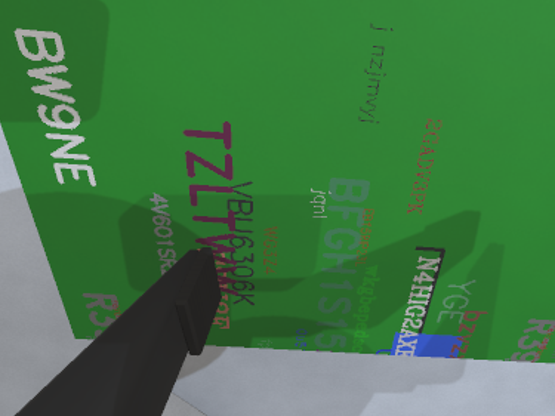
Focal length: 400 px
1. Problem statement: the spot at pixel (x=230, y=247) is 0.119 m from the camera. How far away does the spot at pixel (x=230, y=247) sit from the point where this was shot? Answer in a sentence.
The spot at pixel (x=230, y=247) is at a depth of 0.119 m.
